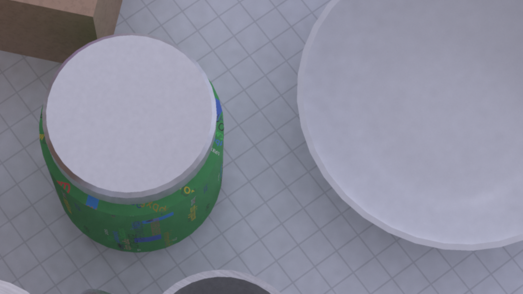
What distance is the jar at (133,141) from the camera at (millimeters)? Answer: 642
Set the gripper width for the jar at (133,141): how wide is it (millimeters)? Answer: 83
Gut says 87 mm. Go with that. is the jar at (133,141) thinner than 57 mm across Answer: no
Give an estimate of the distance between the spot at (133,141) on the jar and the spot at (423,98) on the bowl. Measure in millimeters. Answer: 179
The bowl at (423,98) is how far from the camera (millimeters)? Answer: 748
